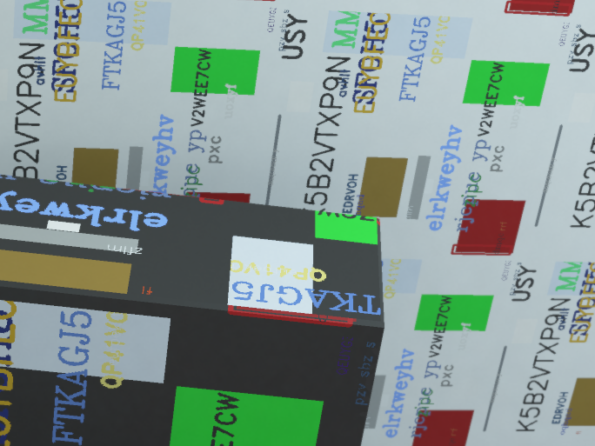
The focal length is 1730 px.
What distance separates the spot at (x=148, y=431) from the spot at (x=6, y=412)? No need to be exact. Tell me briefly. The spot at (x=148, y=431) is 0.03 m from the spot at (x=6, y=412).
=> It's 0.03 m.
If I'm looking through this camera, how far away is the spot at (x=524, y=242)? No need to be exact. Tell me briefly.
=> 0.43 m.
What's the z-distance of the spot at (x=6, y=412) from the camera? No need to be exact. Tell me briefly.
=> The camera is 0.37 m from the spot at (x=6, y=412).
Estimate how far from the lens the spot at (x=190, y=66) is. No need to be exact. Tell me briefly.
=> It's 0.39 m away.
